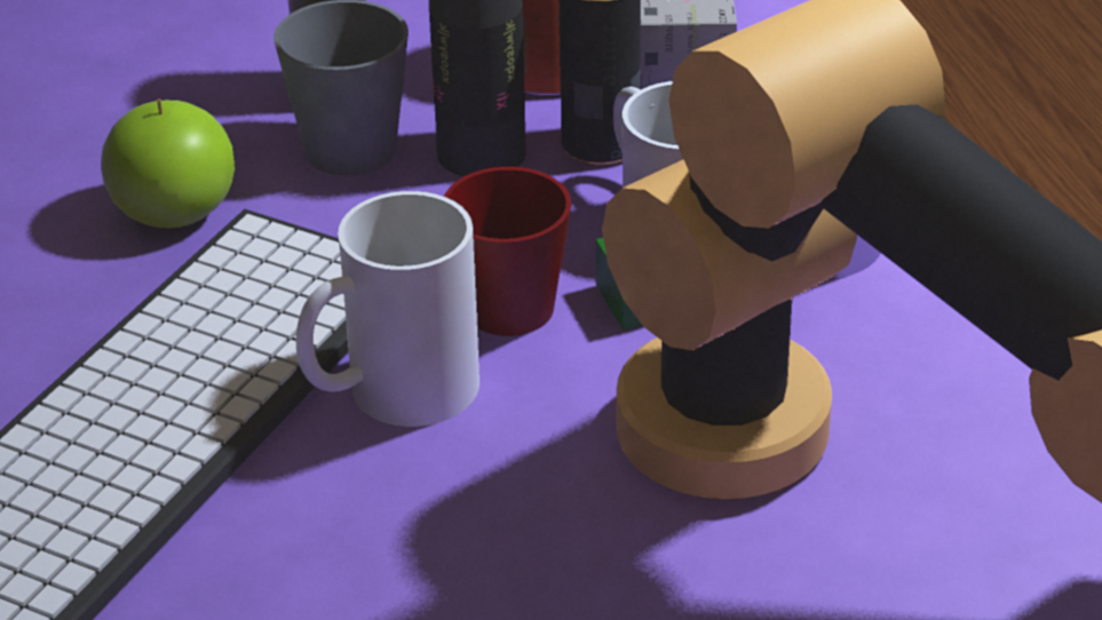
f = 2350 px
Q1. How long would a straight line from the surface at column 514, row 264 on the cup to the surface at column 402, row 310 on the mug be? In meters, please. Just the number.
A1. 0.1

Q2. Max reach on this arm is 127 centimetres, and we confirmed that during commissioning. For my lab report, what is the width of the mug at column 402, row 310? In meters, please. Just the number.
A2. 0.1

